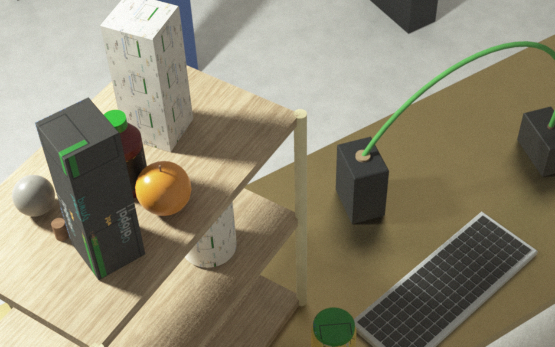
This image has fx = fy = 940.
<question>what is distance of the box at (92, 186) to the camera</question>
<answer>That's 103.2 cm.</answer>
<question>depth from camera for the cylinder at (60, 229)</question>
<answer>116.8 cm from the camera.</answer>
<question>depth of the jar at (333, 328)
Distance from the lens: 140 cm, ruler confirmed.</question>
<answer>The answer is 140 cm.</answer>
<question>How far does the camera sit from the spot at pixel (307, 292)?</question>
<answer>155.6 cm from the camera.</answer>
